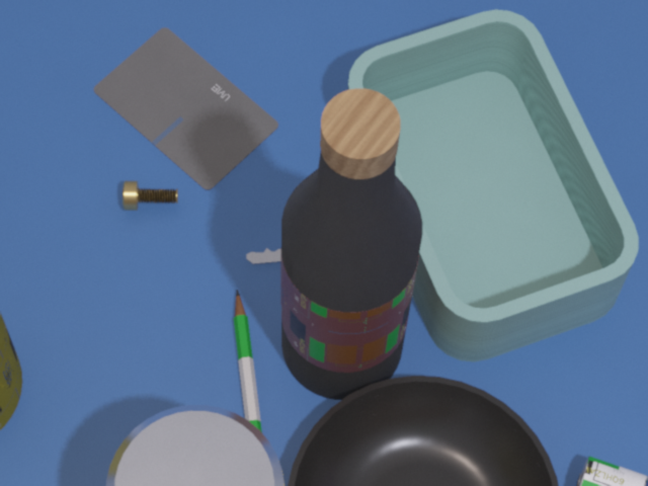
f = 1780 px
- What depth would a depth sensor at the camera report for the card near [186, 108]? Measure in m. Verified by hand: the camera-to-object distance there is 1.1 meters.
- 1.1 meters.
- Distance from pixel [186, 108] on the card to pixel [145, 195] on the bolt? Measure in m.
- 0.07 meters.
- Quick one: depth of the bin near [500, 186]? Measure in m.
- 1.08 meters.
